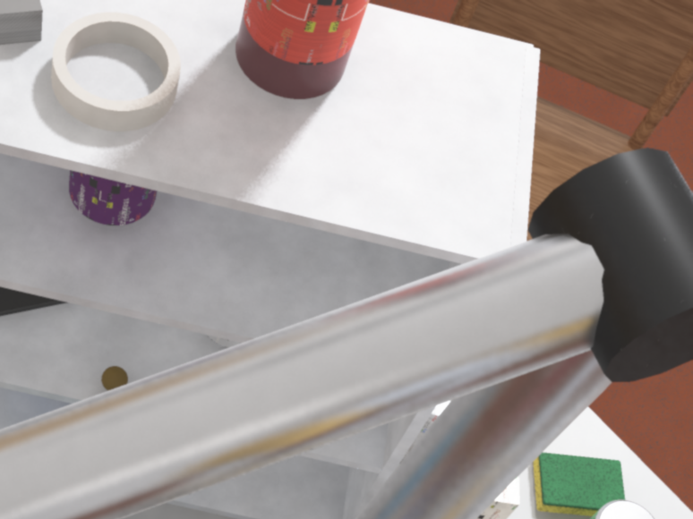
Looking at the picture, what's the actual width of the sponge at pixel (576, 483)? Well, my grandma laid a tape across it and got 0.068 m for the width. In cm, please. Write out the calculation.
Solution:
Real size ≈ 6.8 cm (given)
Answer: 6.8 cm
